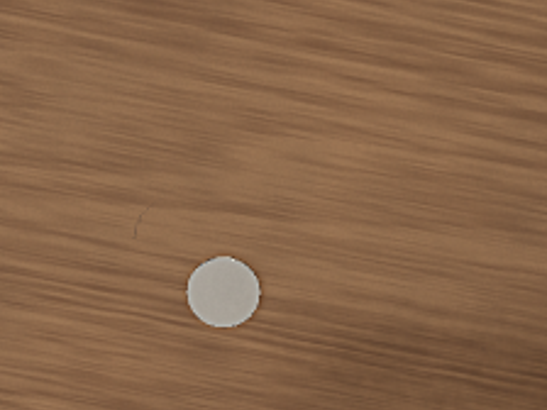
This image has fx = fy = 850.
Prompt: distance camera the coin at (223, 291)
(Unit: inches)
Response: The camera sees the coin at (223, 291) at a depth of 10.9 in.

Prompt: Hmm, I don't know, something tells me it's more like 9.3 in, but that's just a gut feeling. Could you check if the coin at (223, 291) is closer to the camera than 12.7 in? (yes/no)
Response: Yes

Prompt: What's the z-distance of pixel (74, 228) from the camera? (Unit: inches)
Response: Along the camera's viewing axis, pixel (74, 228) is 10.7 in out.

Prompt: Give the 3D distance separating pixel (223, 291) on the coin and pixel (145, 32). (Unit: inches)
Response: Straight-line distance, pixel (223, 291) on the coin to pixel (145, 32): 3.3 in.

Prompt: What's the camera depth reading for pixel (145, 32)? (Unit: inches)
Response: Pixel (145, 32) has a depth from the camera of 10.3 in.

